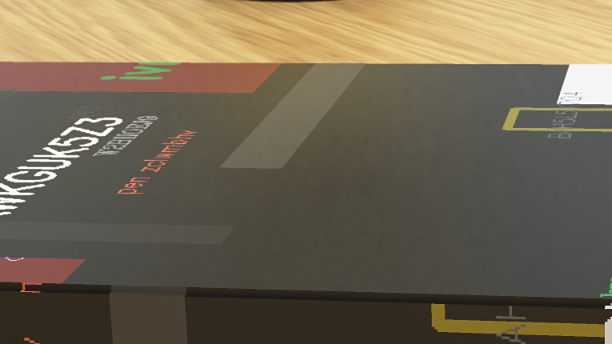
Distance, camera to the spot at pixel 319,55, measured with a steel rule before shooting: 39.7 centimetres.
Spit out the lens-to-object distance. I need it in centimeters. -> 39.7 centimetres
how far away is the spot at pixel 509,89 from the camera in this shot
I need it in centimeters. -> 28.7 centimetres
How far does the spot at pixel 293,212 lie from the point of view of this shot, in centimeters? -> 22.9 centimetres
